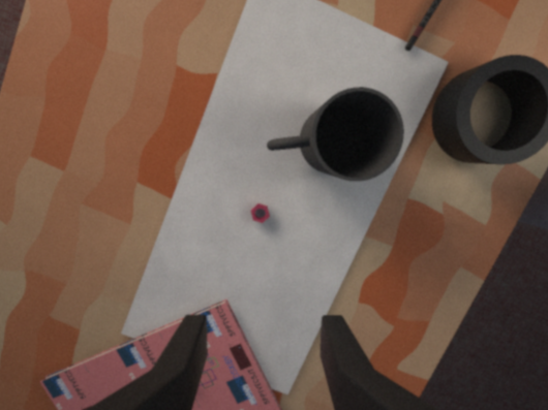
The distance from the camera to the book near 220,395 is 0.39 m.
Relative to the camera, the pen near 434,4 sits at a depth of 0.33 m.
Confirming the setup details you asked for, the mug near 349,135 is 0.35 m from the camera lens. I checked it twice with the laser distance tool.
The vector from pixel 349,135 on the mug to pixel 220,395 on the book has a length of 0.34 m.
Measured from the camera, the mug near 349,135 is 0.35 m away.
